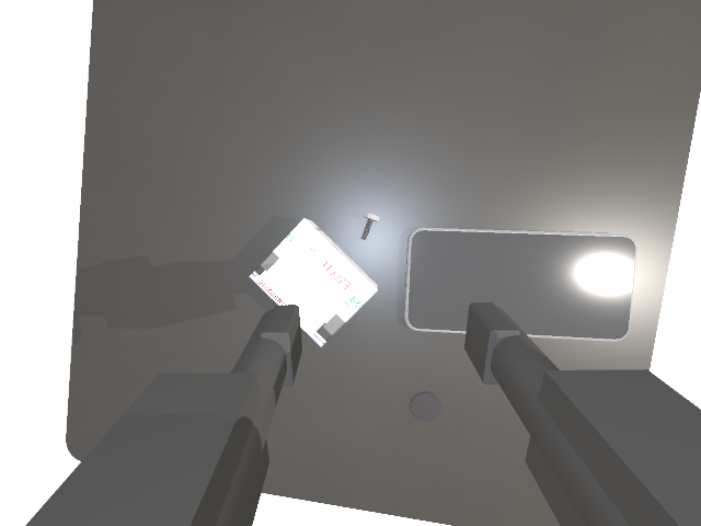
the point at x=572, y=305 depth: 0.23 meters
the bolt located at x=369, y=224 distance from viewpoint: 0.23 meters
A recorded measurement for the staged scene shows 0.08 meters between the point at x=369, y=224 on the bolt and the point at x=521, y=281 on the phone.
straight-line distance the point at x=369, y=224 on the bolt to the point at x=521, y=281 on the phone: 0.08 meters
